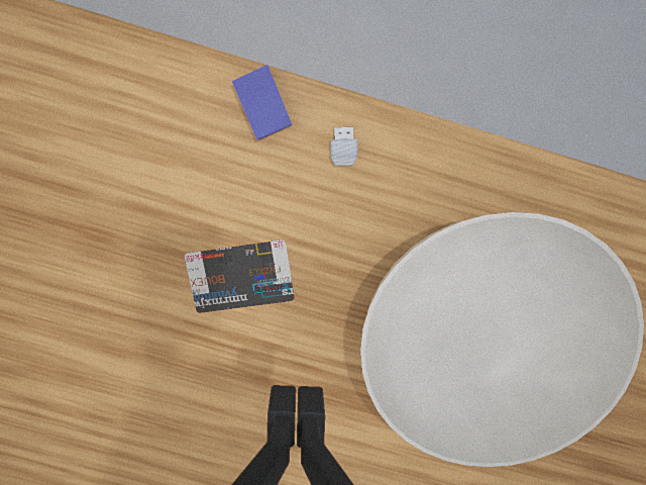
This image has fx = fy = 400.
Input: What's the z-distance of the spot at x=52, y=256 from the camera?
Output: Approx. 0.32 m
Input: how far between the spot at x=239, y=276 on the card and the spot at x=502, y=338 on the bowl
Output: Approx. 0.229 m
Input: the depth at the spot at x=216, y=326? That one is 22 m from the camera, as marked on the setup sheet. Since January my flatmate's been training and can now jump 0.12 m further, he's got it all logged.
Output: 22 m can't be right. It looks like about 0.342 m.
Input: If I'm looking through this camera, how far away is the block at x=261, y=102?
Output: Approx. 0.289 m
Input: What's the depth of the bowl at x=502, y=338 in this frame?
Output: Approx. 0.352 m
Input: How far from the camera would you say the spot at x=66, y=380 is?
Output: Approx. 0.346 m
